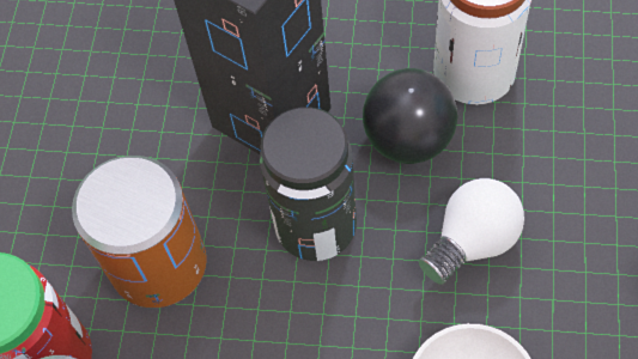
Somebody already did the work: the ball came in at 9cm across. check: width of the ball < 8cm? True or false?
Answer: false
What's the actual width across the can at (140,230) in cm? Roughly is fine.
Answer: 9cm
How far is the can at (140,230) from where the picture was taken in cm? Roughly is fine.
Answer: 86cm
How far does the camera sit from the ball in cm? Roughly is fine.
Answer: 96cm
